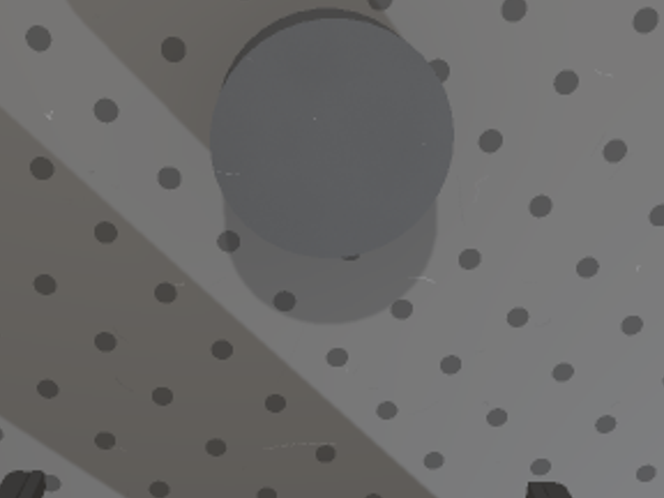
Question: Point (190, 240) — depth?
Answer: about 23.1 cm

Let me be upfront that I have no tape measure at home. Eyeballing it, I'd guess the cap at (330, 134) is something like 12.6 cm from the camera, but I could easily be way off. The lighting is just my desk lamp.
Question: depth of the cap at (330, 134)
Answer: about 19.4 cm

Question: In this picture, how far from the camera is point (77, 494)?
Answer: about 26 cm

